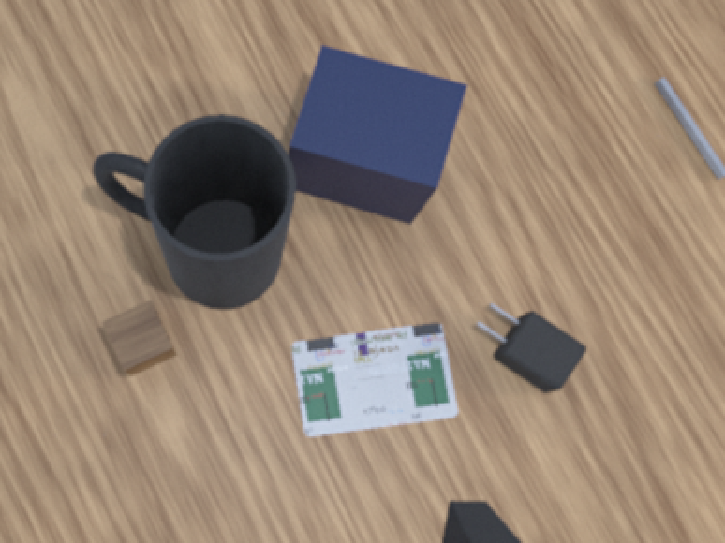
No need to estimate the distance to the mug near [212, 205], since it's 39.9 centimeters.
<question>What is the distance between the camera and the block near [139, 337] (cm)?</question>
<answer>About 35.5 centimeters.</answer>
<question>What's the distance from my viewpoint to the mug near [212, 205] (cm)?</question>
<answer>39.9 centimeters.</answer>
